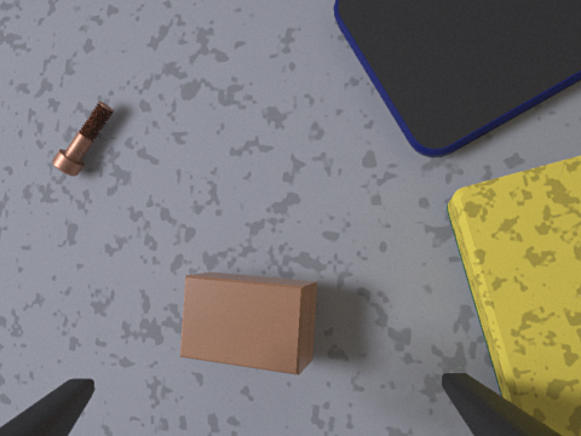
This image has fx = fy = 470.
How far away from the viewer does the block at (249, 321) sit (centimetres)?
16.6

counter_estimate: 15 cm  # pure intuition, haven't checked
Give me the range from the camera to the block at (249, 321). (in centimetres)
16.6

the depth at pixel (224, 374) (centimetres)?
19.3

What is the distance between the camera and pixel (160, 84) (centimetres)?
20.8

